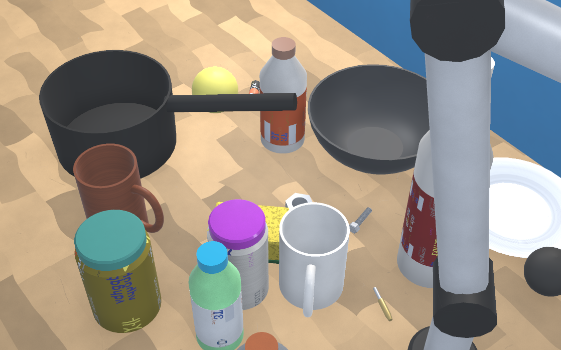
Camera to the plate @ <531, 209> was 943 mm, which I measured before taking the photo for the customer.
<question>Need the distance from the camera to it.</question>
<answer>943 mm.</answer>
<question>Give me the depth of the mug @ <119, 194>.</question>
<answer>Roughly 835 mm.</answer>
